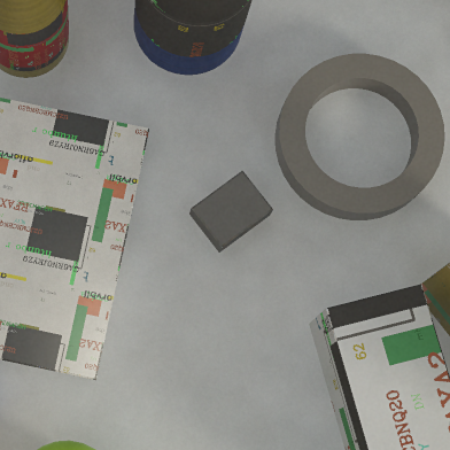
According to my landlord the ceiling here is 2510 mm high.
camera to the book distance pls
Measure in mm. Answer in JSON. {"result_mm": 981}
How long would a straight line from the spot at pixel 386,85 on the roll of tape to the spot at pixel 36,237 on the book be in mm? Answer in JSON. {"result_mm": 257}
